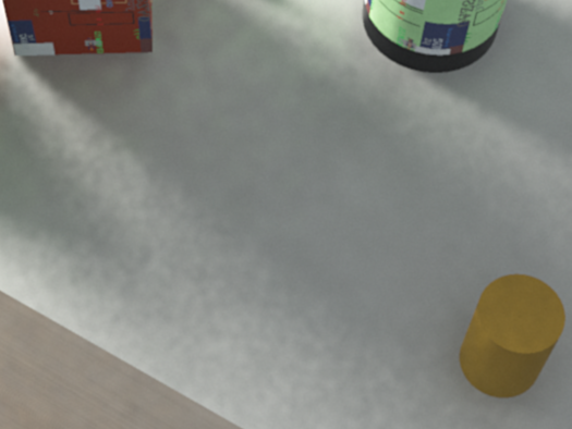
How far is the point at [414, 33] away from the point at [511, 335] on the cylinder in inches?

6.6 inches

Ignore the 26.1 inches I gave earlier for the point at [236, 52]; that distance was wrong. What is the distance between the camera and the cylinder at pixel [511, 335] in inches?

20.3 inches

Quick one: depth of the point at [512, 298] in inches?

20.6 inches

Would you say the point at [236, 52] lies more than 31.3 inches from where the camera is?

No

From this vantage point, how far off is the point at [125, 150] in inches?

23.9 inches

